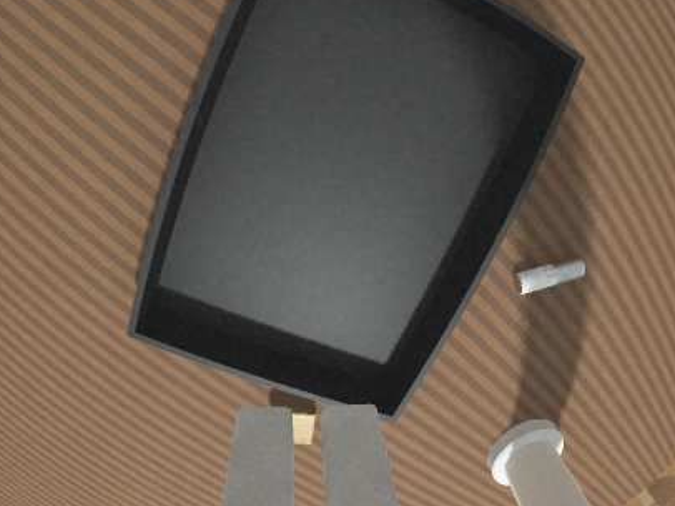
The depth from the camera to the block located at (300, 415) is 337 mm.
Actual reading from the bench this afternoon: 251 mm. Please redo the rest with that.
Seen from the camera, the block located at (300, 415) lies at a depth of 251 mm.
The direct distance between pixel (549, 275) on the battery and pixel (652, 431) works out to 271 mm.
